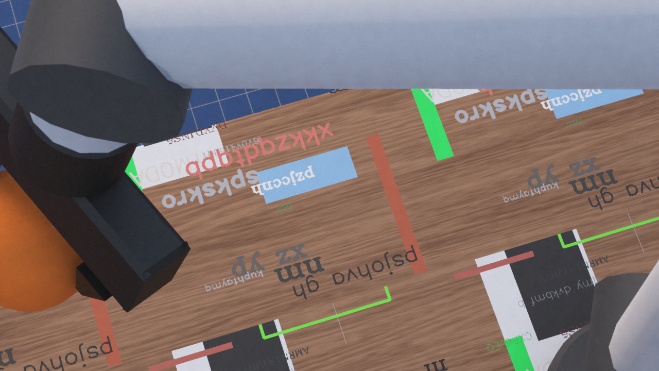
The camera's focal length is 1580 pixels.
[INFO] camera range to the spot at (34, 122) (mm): 720
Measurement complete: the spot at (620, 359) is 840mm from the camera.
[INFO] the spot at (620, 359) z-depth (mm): 840
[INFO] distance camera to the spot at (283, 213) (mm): 1024
